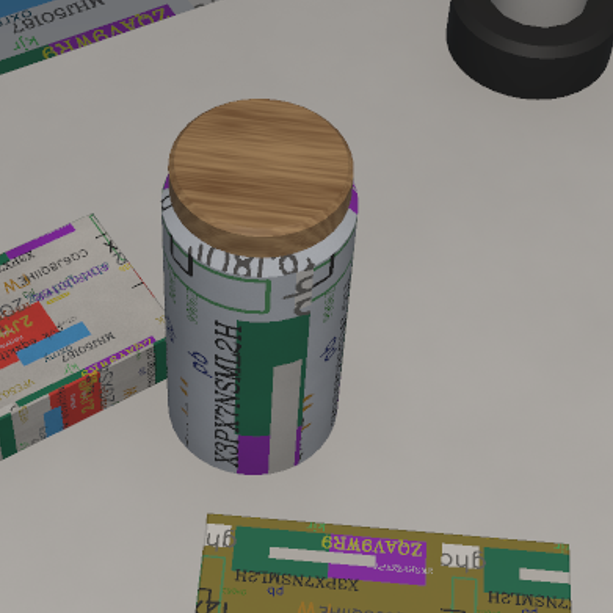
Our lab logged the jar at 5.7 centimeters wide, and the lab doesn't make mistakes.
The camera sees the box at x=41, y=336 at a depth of 60 centimeters.
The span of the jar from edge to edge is 5.7 centimeters.
